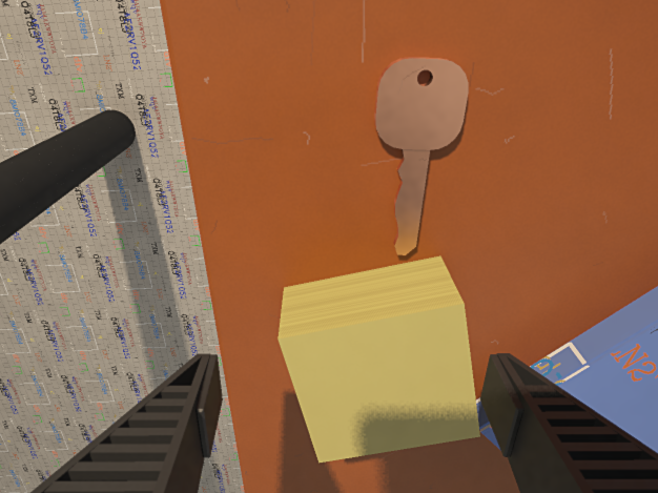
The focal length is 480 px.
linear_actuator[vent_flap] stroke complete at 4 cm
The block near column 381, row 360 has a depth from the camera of 13.4 cm.
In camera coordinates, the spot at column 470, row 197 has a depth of 14.1 cm.
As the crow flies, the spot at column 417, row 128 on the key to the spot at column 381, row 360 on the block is 6.3 cm.
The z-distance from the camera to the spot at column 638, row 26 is 12.1 cm.
